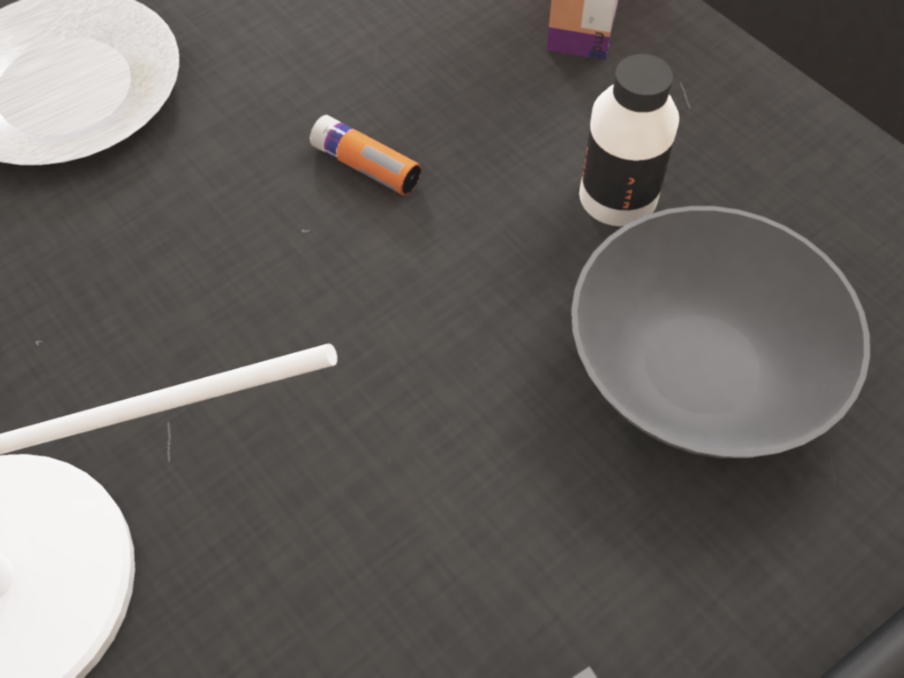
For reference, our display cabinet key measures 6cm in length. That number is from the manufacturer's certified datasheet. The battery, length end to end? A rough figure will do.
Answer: 7cm
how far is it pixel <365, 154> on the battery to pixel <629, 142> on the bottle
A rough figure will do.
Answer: 16cm
